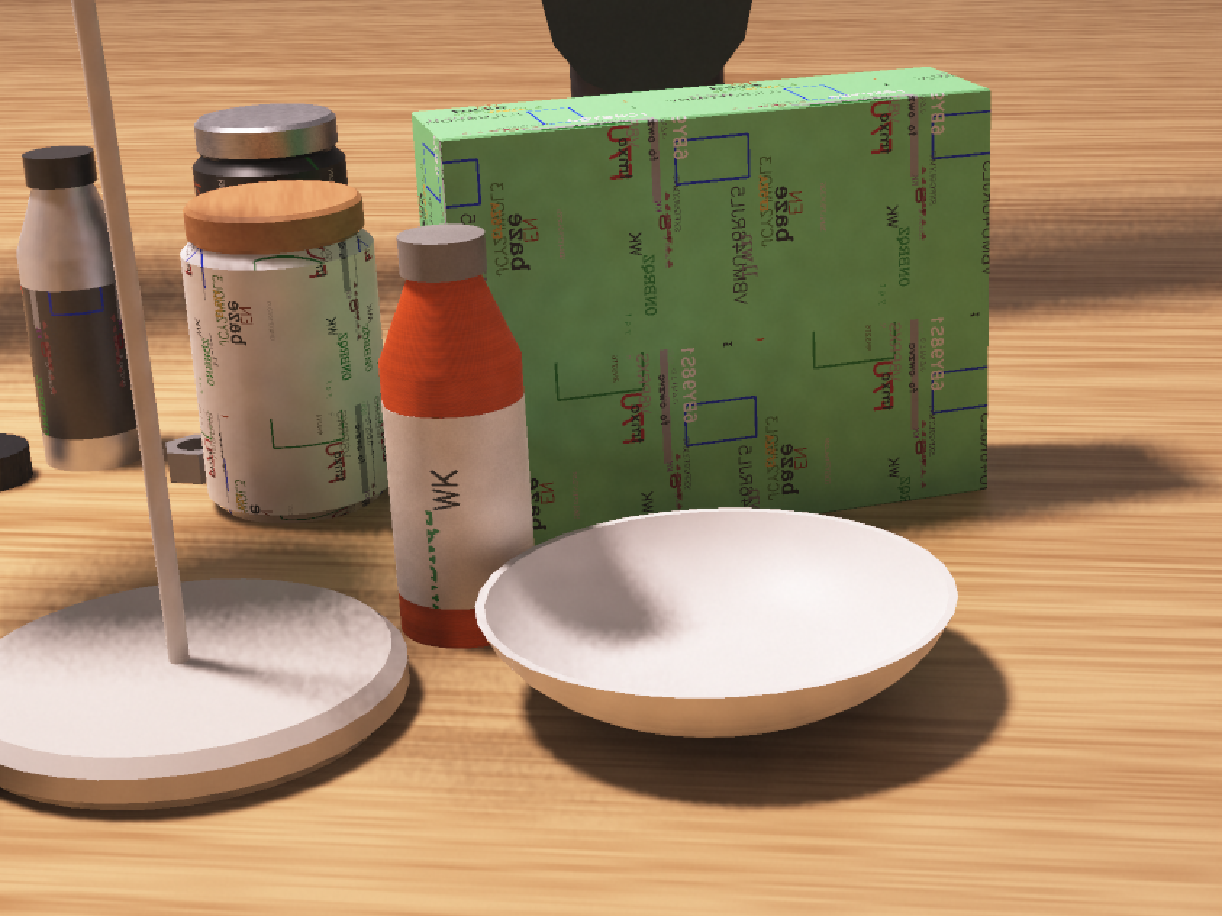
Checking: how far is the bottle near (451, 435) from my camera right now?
74.3 centimeters

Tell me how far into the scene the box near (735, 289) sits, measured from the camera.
84 centimeters

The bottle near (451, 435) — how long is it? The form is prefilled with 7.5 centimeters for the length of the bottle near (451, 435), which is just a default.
14.8 centimeters

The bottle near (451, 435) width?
4.9 centimeters

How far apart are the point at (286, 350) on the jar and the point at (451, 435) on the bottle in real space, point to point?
14.8 centimeters

